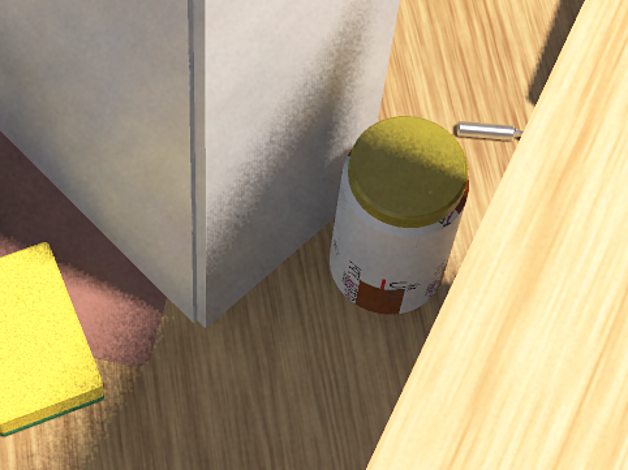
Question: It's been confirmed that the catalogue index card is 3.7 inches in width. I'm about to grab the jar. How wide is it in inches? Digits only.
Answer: 3

